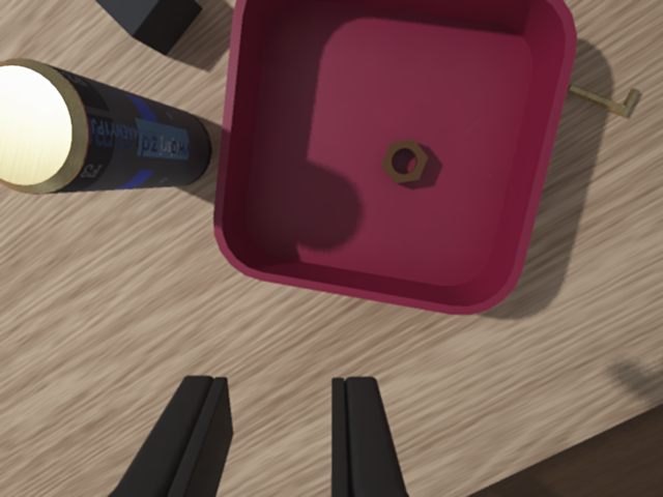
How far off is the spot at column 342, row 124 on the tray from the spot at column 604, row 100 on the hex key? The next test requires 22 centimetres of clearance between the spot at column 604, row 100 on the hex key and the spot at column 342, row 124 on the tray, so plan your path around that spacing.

16.2 centimetres

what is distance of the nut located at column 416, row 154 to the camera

26.1 centimetres

